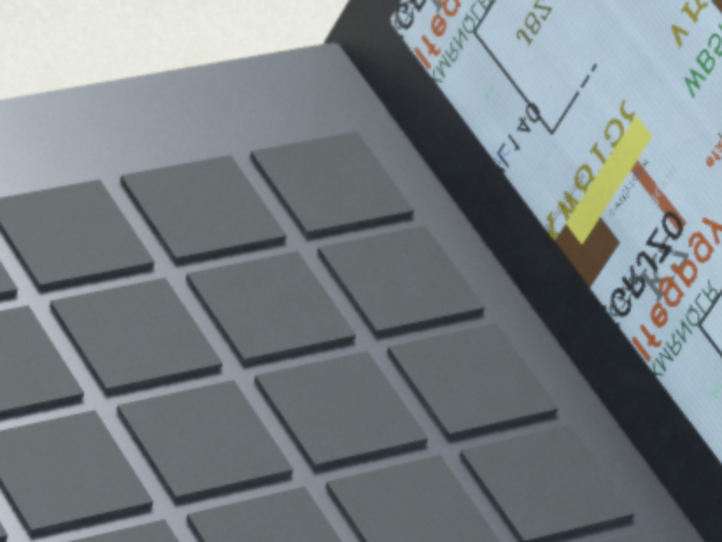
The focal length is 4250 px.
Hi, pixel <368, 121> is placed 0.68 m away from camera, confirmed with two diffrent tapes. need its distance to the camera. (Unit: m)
0.68 m

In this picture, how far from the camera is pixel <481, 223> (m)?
Approximately 0.665 m

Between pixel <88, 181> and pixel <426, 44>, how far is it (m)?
Approximately 0.061 m

